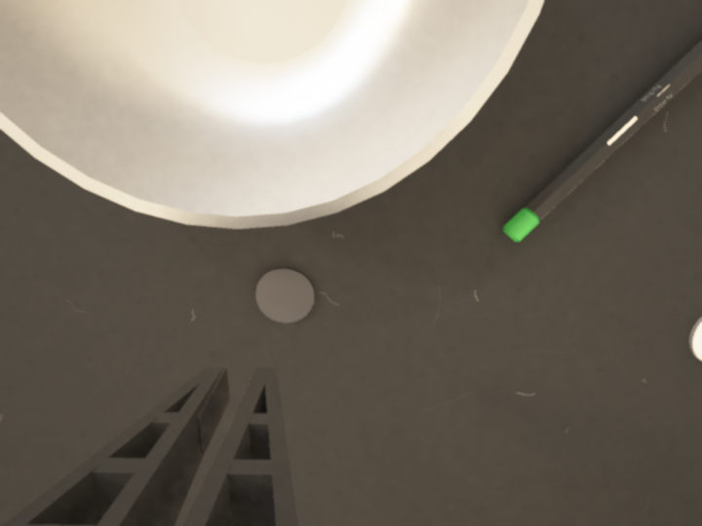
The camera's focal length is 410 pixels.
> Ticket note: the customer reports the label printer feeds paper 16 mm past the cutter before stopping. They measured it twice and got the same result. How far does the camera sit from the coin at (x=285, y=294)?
150 mm.
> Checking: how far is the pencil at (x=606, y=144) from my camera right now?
129 mm.
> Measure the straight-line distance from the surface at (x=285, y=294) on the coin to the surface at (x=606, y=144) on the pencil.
118 mm.
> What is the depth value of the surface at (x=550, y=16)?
124 mm.
